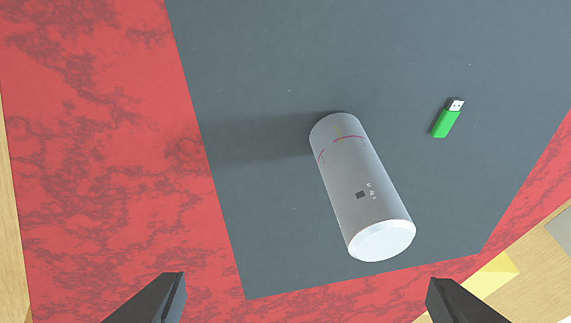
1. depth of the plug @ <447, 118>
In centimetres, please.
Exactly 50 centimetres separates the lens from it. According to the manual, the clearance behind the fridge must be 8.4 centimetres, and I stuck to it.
The depth is 50 centimetres.
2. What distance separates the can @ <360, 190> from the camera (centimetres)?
It's 37.5 centimetres away.
